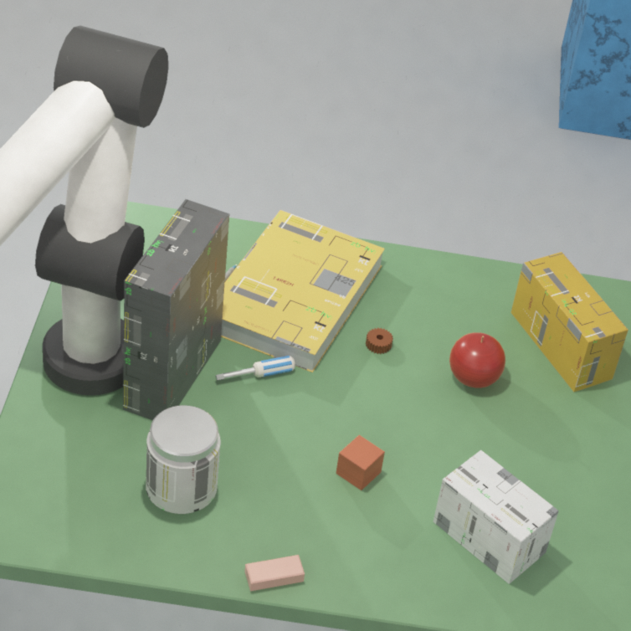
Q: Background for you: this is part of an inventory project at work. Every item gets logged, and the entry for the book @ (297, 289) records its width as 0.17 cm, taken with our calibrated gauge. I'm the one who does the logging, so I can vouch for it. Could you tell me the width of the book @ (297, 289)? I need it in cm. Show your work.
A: 0.17 cm can't be right, so I'll go by the picture.
Distance from the camera ≈ 212.6 cm
Endpoints: (236, 267), (352, 312)
Size in the image = √((352 − 236)² + (312 − 267)²) = 124 px
Focal length ≈ 1580 px
Physical size = distance from the camera × size in the image / focal length = 212.6 × 124 / 1580 = 16.7 cm
